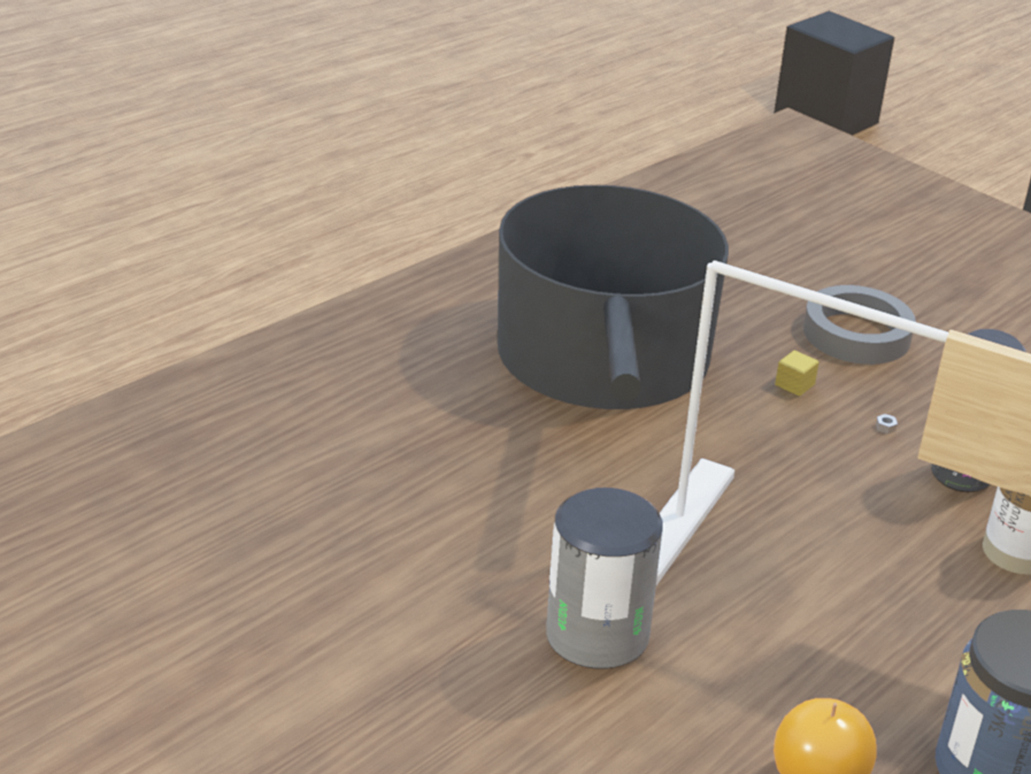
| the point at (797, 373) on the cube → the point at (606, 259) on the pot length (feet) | 0.7 |
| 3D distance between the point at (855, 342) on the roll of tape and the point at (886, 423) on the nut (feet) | 0.4 |
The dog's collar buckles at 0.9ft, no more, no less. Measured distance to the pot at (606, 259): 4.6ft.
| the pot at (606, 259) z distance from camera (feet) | 4.6 |
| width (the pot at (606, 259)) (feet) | 0.5 |
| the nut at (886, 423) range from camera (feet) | 4.3 |
